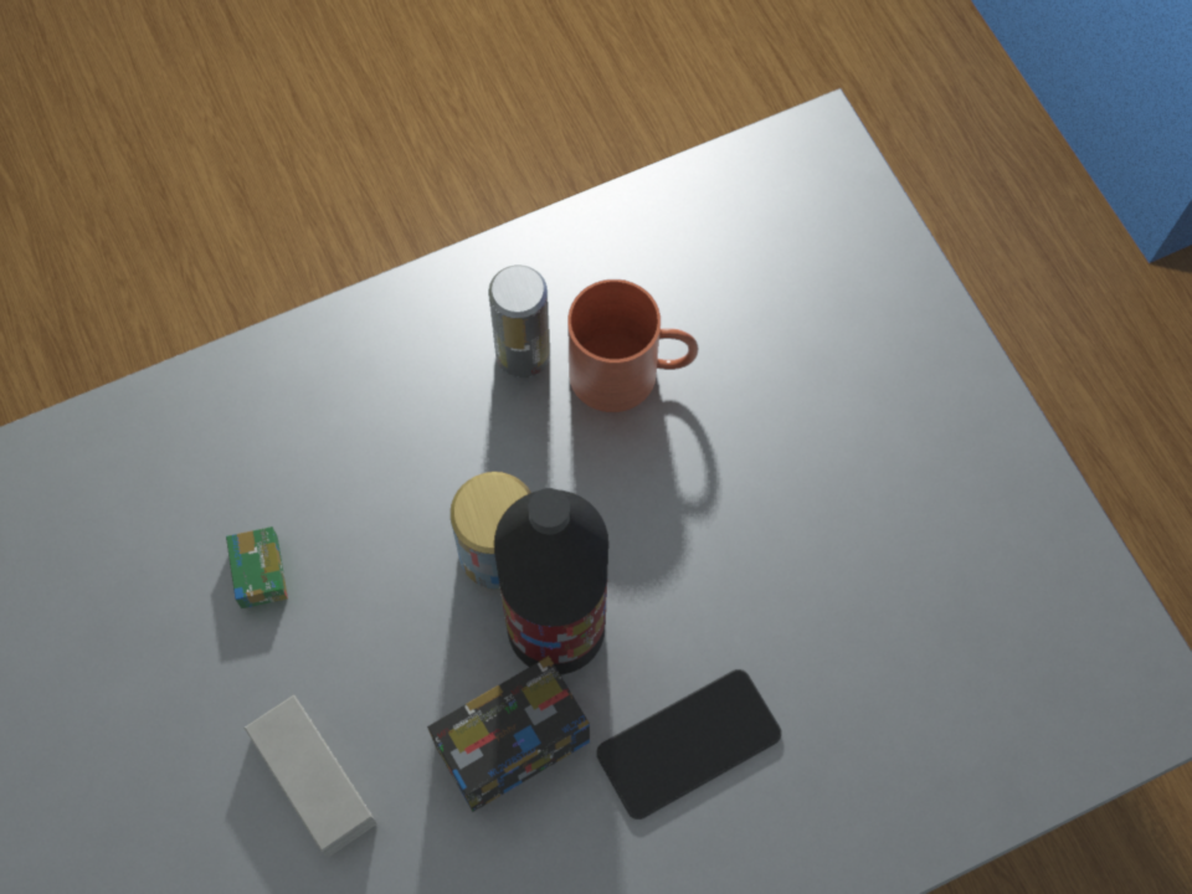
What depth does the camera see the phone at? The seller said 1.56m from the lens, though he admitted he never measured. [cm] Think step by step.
Physical span ≈ 7.2 cm
Edge pixels: (668, 706), (709, 780)
Span in the image = √((709 - 668)² + (780 - 706)²) = 85 px
Focal length ≈ 1620 px
Distance from the camera = focal length × physical span / span in the image = 1620 × 7.2 / 85 = 137.2 cm
